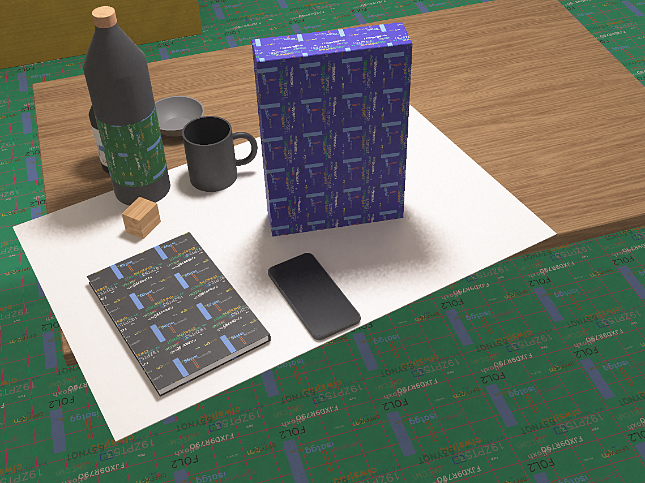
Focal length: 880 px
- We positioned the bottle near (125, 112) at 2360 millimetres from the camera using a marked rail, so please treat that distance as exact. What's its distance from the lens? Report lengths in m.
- 2.36 metres
